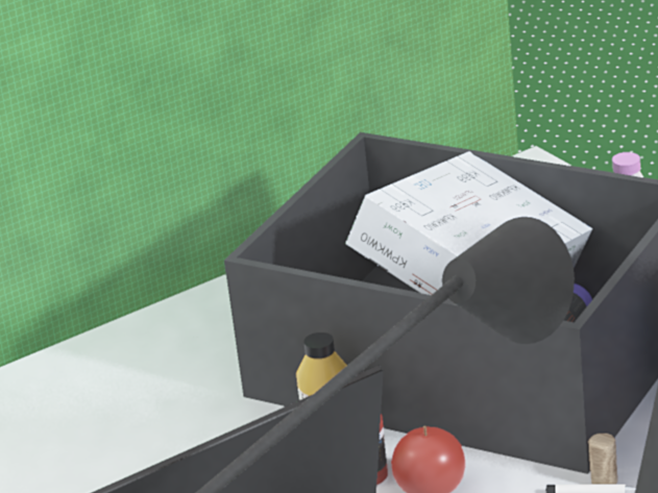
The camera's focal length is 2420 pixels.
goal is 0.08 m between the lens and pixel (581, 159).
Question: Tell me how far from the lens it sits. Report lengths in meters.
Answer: 4.62

